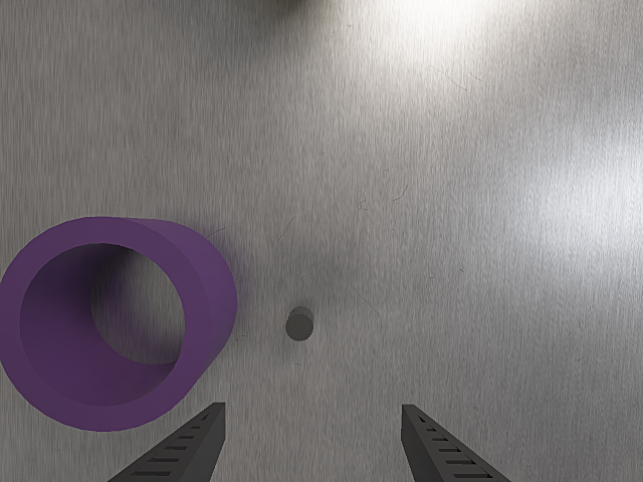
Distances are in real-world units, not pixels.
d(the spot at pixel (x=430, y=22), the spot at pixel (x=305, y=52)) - 75 mm
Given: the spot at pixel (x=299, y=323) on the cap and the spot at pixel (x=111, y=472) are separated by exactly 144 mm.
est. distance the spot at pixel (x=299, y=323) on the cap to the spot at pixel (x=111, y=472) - 144 mm
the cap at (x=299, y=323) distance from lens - 173 mm
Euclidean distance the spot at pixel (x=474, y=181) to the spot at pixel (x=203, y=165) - 152 mm
